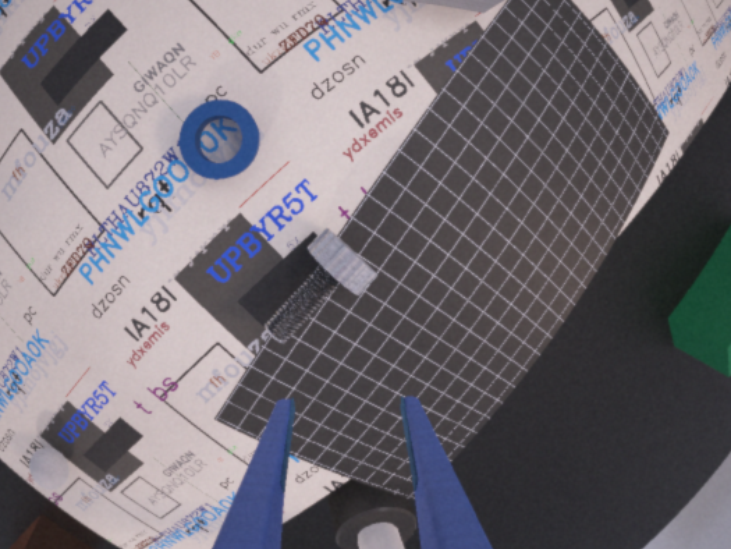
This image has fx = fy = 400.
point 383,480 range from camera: 364 mm.
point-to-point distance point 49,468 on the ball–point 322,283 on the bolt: 315 mm.
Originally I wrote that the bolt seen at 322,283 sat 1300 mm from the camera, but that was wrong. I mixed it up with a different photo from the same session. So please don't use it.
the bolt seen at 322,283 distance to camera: 264 mm.
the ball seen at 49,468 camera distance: 252 mm.
